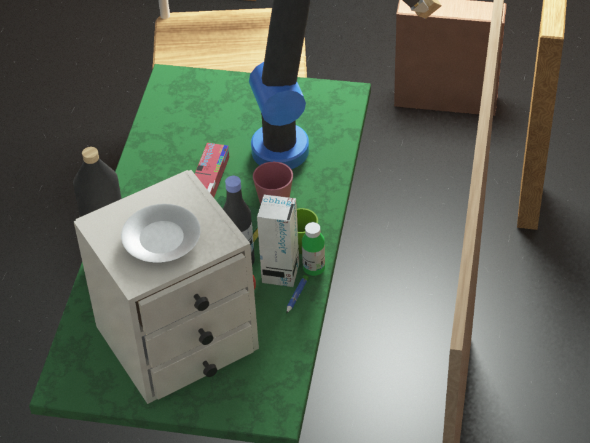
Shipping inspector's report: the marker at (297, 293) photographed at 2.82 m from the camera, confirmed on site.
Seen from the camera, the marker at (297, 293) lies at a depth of 2.82 m.
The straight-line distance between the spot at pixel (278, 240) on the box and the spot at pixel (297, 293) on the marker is 0.13 m.
